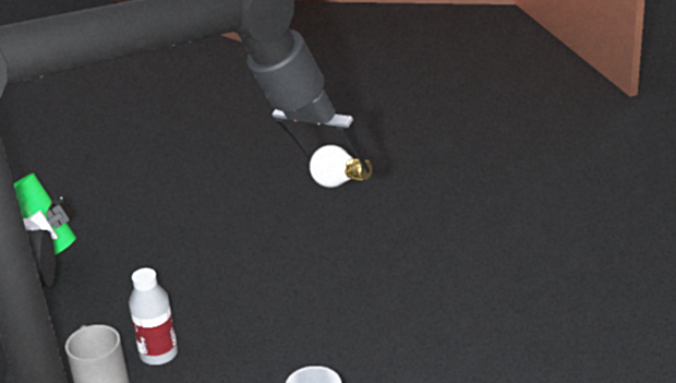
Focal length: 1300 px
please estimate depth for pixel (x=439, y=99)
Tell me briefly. The depth of pixel (x=439, y=99) is 7.4 ft.
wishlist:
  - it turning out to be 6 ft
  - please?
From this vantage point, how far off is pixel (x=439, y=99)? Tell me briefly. The z-distance from the camera to pixel (x=439, y=99) is 7.4 ft.
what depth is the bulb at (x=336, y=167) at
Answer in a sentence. Along the camera's viewing axis, the bulb at (x=336, y=167) is 5.3 ft out.
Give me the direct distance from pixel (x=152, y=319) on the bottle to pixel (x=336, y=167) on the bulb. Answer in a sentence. The 3D distance between pixel (x=152, y=319) on the bottle and pixel (x=336, y=167) on the bulb comes to 1 ft.
